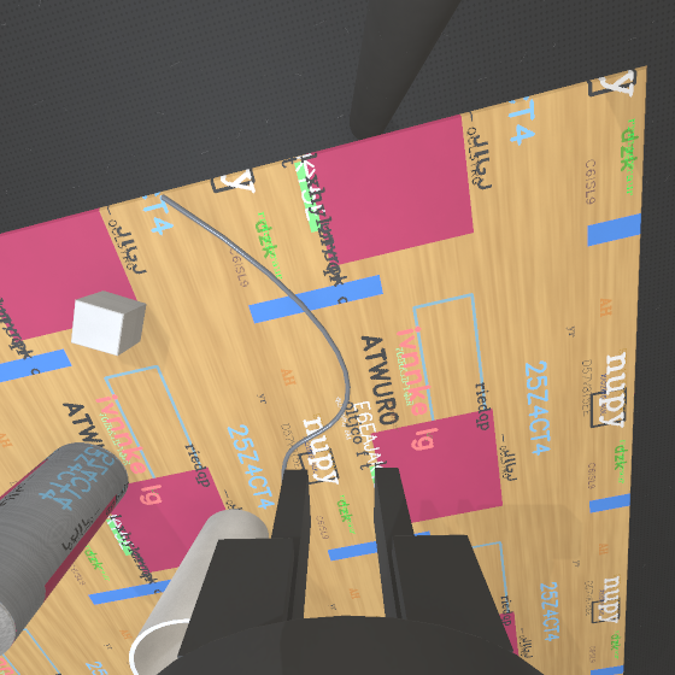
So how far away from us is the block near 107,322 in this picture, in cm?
about 23 cm
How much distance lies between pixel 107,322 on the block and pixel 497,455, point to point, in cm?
about 31 cm
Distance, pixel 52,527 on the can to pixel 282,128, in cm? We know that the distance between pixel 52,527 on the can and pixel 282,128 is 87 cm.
87 cm
